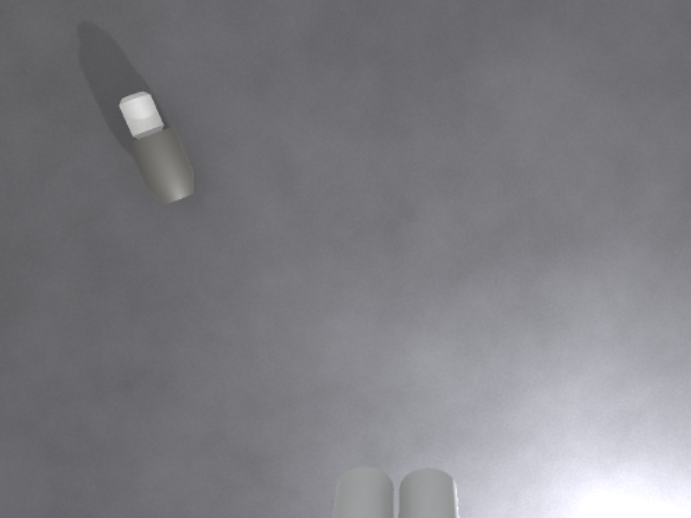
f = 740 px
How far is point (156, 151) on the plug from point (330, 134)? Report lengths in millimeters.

59 millimeters

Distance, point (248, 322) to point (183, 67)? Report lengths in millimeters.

93 millimeters

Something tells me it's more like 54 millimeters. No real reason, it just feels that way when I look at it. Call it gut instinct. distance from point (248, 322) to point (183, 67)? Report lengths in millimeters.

93 millimeters

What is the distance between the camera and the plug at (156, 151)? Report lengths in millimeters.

246 millimeters

